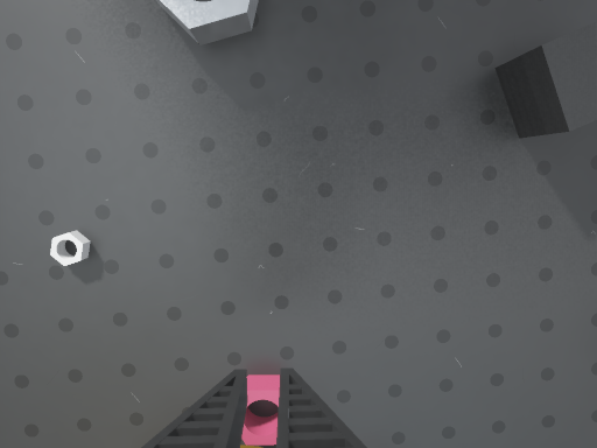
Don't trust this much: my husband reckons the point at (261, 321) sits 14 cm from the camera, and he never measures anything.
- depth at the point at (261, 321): 18.6 cm
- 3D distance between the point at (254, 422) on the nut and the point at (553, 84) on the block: 18.3 cm
